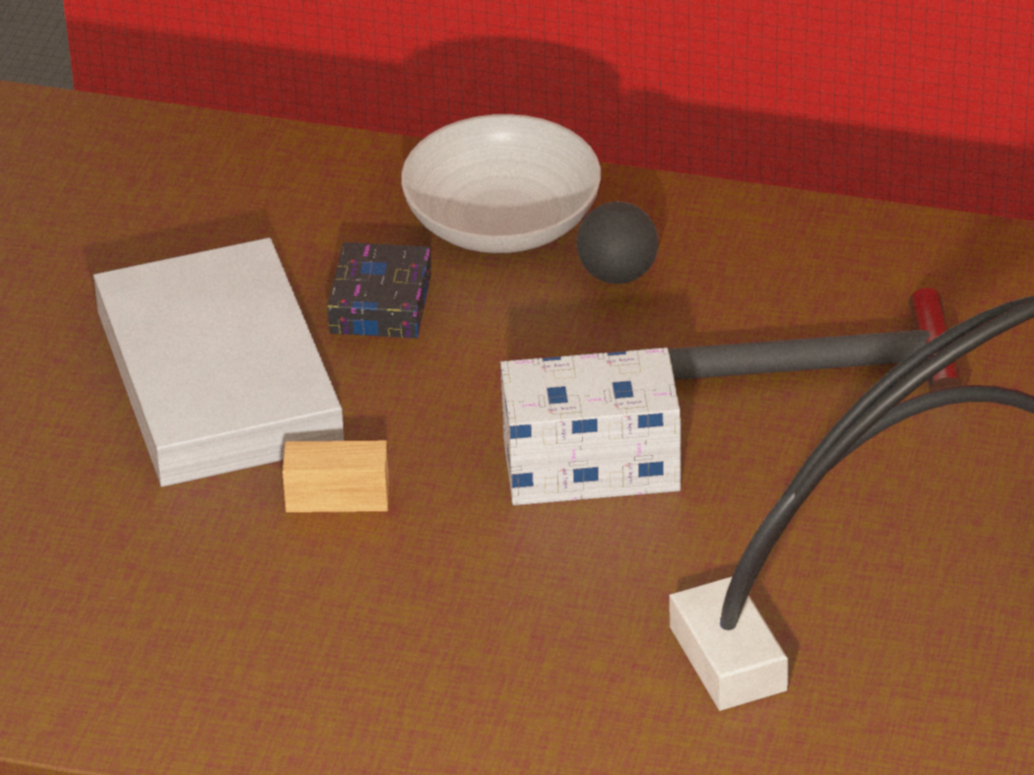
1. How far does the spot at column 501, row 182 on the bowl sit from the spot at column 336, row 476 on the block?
I get 0.42 m.
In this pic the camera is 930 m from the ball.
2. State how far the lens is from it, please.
930 m can't be right. It looks like about 3.49 m.
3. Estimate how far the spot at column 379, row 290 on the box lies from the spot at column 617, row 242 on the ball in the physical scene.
That's roughly 0.19 m.
